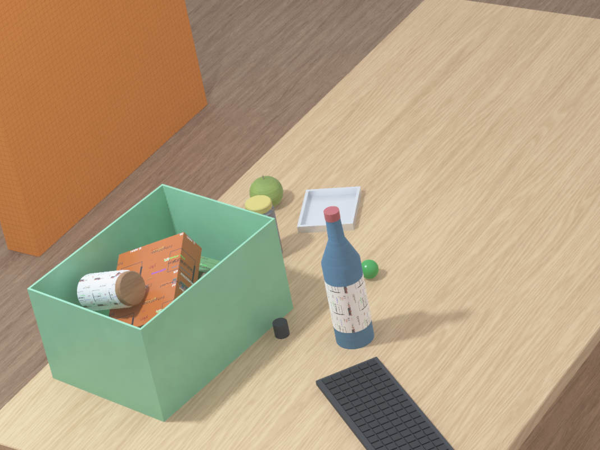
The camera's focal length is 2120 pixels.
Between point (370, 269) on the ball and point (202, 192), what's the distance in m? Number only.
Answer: 1.67
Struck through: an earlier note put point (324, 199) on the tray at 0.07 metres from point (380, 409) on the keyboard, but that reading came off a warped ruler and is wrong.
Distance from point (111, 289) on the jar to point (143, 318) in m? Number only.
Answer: 0.08
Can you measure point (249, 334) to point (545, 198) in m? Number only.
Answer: 0.73
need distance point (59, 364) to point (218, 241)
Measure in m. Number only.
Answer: 0.41
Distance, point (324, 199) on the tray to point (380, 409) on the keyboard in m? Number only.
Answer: 0.77
